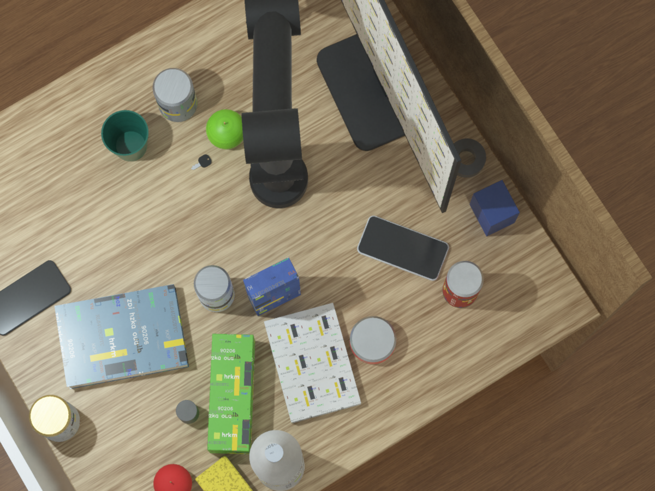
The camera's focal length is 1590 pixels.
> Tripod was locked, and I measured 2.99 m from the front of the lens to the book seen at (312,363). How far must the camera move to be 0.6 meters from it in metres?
2.39
